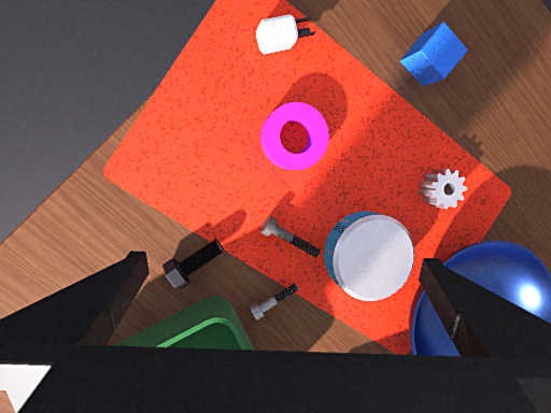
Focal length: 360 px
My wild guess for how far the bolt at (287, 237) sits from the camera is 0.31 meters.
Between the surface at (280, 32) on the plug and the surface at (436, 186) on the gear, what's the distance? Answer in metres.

0.208

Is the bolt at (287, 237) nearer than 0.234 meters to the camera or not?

No.

